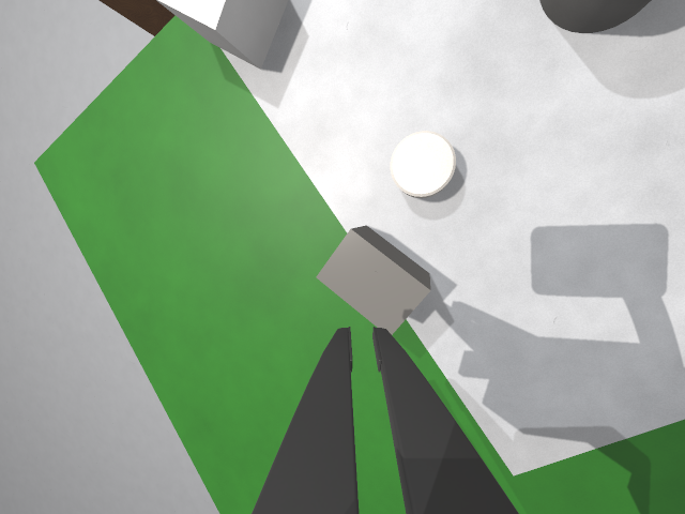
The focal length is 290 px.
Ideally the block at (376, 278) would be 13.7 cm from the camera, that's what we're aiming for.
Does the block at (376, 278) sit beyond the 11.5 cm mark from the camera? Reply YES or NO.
YES

